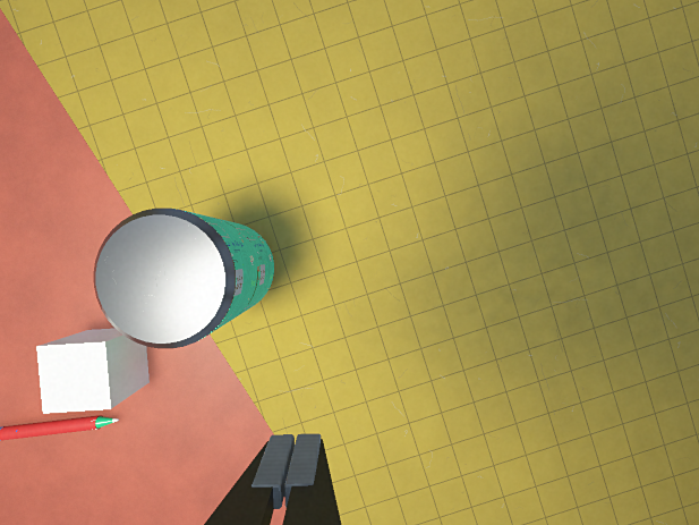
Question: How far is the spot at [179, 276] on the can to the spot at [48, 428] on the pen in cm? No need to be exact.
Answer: 23 centimetres

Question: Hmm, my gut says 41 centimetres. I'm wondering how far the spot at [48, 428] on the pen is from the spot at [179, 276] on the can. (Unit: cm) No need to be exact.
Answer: 23 centimetres

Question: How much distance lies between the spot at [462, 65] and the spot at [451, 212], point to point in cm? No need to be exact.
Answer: 12 centimetres

